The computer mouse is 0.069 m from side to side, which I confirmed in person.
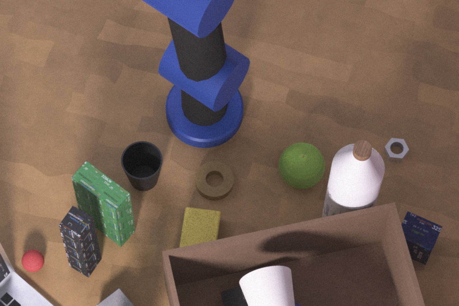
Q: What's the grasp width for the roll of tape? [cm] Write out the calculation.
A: Depth: about 266.3 cm
Opposite edges: (195, 180), (233, 180)
Apparent size = 233 - 195 = 38 px
Focal length: about 1480 px
True size = depth * apparent size / focal length = 266.3 * 38 / 1480 = 6.8 cm
